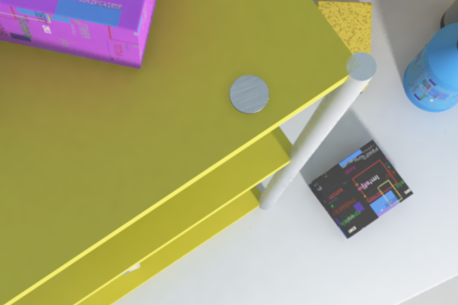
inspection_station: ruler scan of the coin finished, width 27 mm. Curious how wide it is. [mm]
27 mm
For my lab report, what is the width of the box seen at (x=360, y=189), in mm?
103 mm
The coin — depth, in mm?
643 mm
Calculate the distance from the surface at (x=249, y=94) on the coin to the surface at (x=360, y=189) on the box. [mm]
612 mm
